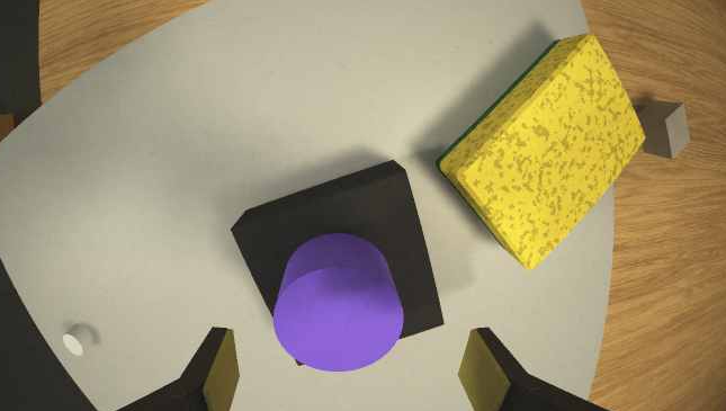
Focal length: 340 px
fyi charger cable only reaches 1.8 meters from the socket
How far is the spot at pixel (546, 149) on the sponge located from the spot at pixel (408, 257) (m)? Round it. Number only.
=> 0.08
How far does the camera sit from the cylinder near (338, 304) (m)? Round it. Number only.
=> 0.12
